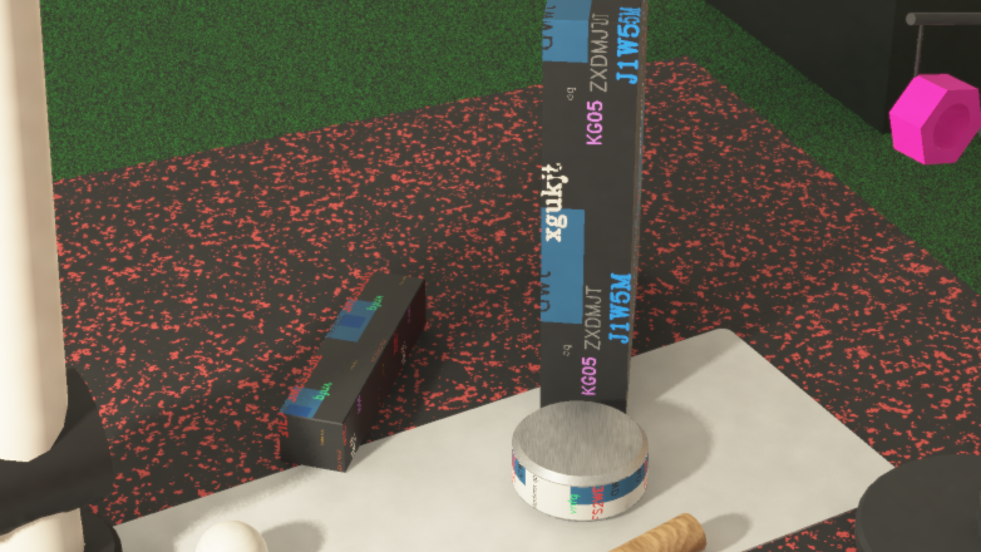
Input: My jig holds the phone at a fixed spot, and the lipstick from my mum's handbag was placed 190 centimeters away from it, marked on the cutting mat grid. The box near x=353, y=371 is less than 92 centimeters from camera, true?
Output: no
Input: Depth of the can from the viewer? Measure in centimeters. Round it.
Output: Roughly 114 centimeters.
